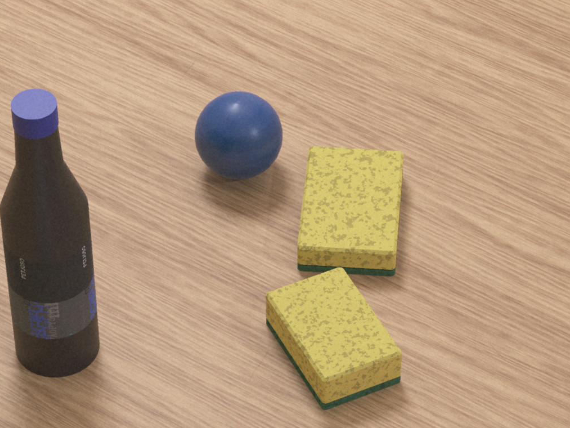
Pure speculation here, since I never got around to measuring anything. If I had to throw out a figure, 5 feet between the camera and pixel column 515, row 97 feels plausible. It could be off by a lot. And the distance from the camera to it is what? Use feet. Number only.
6.5
